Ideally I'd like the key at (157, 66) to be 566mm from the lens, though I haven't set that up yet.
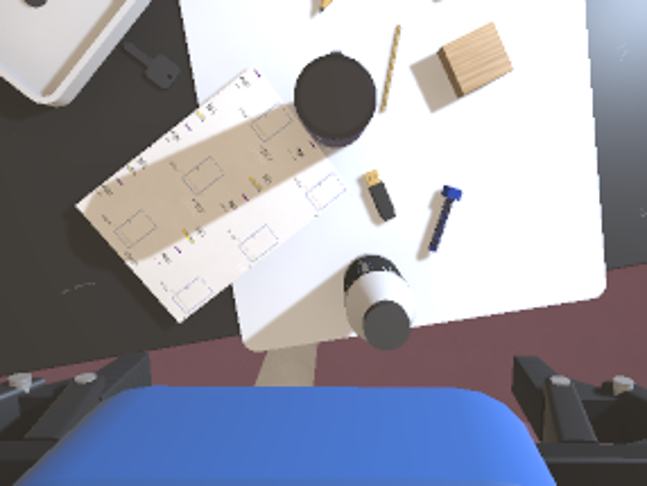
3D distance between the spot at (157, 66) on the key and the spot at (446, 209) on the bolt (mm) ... 271
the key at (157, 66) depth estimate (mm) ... 487
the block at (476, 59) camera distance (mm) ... 454
